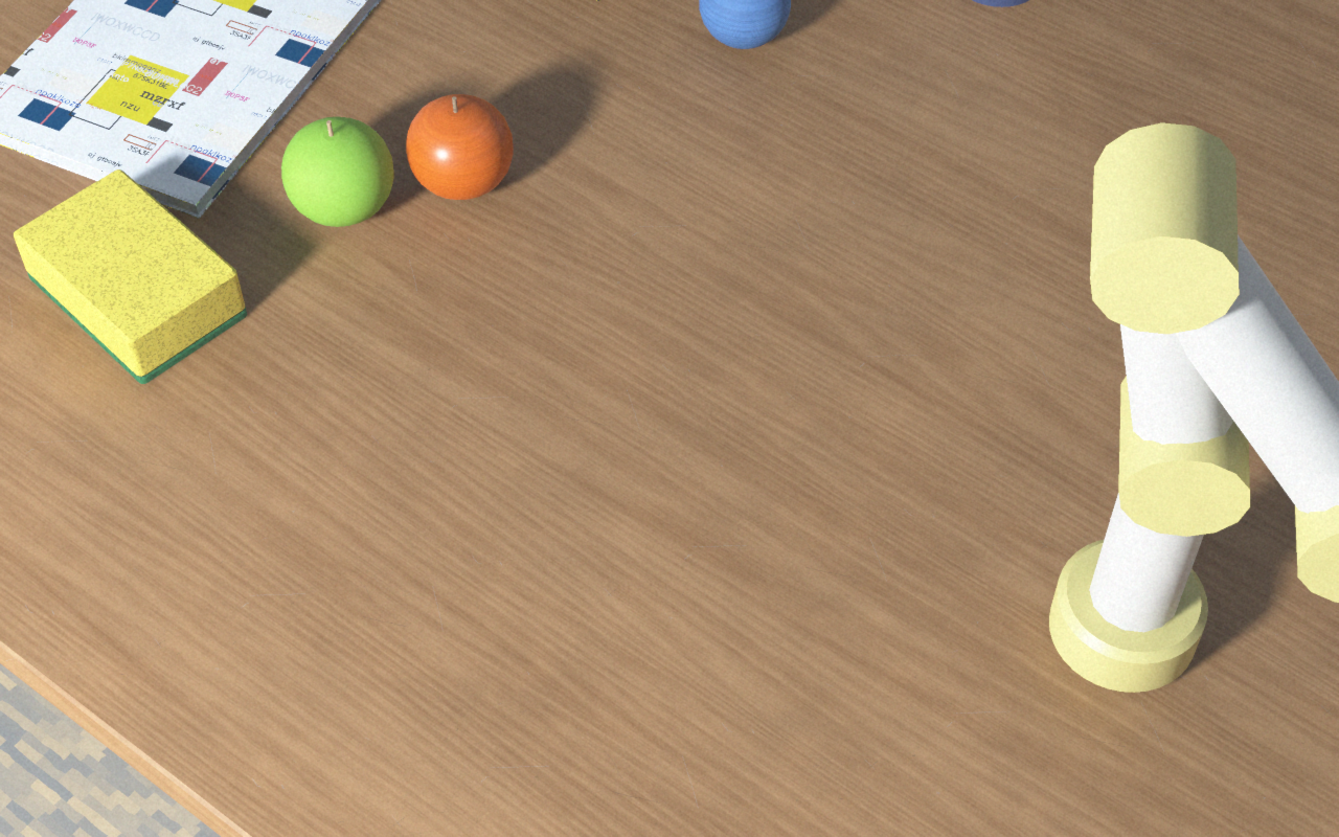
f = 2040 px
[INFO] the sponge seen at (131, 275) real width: 79 mm
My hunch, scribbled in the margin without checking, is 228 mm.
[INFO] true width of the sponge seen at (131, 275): 79 mm
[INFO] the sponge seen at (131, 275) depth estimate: 1112 mm
